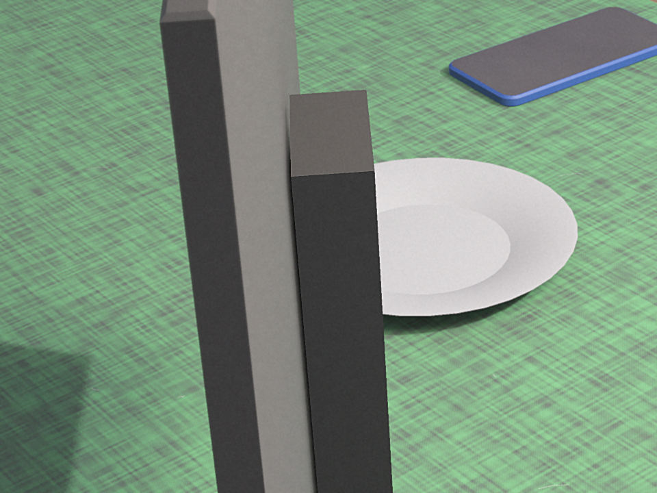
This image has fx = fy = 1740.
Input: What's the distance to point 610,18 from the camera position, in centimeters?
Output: Roughly 125.1 cm.
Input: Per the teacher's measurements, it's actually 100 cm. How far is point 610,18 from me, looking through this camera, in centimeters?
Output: 100 cm.
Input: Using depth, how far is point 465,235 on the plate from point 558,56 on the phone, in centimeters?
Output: Roughly 19.1 cm.
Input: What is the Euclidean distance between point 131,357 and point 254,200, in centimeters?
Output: Roughly 49.9 cm.
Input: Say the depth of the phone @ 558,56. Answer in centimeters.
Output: Roughly 96.2 cm.
